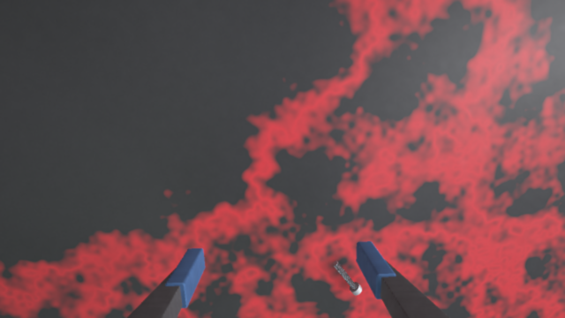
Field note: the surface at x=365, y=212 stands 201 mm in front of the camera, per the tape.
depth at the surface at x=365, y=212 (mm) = 201
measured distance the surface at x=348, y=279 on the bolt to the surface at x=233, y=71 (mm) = 189
